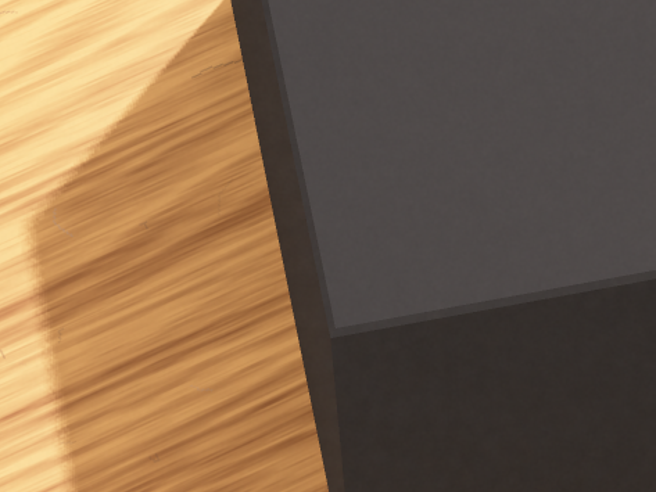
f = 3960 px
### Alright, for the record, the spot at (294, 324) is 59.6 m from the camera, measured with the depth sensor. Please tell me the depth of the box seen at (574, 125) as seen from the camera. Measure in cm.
around 49.7 centimetres

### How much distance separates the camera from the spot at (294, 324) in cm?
59.6 m can't be right. It looks like about 59.6 centimetres.

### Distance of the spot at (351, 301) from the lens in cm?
around 48.7 centimetres

